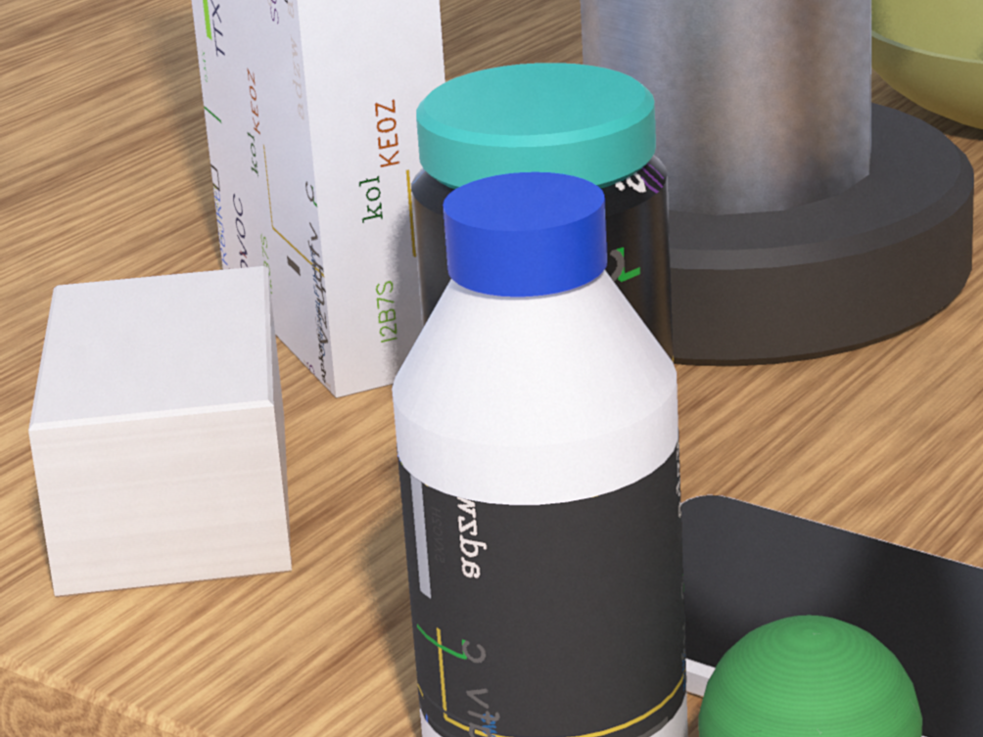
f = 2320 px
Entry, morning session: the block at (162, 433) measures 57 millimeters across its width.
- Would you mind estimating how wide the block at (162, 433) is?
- 57 millimeters.
